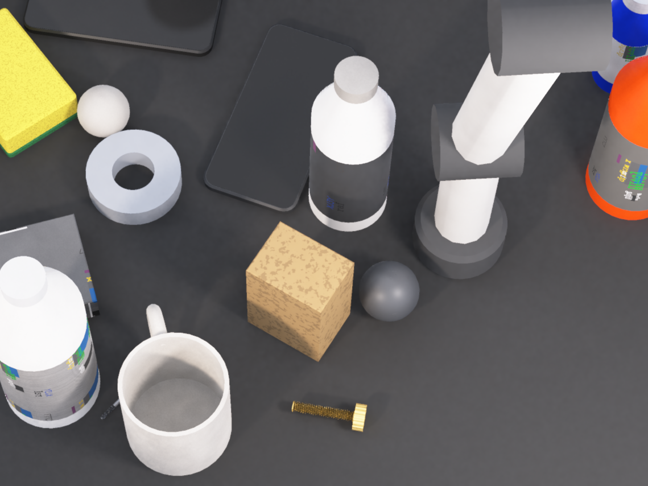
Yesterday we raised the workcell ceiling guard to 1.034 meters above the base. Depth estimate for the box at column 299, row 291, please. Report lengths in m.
Approx. 1.311 meters.
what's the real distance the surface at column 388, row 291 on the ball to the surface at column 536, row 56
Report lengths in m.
Approx. 0.417 meters.
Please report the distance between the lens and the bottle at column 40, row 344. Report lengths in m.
Approx. 1.239 meters.
